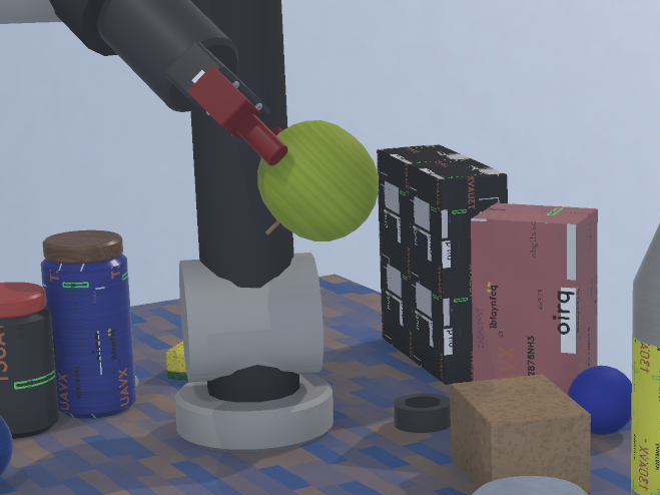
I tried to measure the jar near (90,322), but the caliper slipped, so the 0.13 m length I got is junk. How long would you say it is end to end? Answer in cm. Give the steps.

Depth ≈ 164.2 cm
Edges: (81, 230), (94, 417)
Apparent size = sqrt((94 - 81)^2 + (417 - 230)^2) = 187 px
Focal length ≈ 1930 px
Physical size = depth * apparent size / focal length = 164.2 * 187 / 1930 = 15.9 cm
